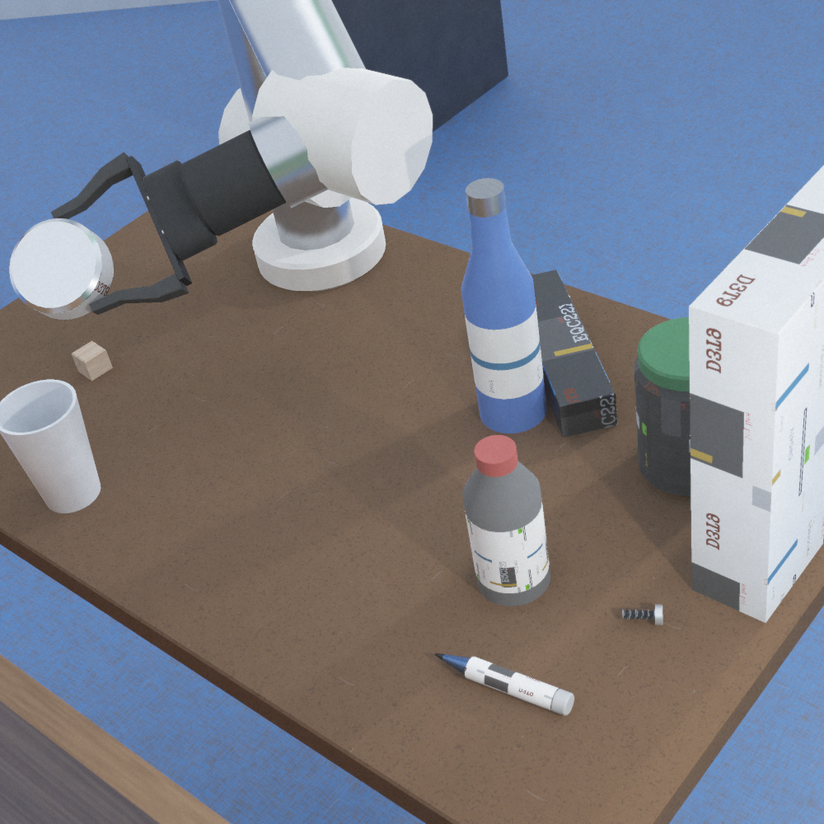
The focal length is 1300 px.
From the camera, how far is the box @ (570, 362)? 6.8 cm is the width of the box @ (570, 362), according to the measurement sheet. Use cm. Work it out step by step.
True size ≈ 6.8 cm (your figure)
Edge pixels: (542, 362), (591, 343)
Size in pixels = √((591 - 542)² + (362 - 343)²) = 53 px
Depth = focal length · true size / size in pixels = 1300 · 6.8 / 53 = 166.8 cm
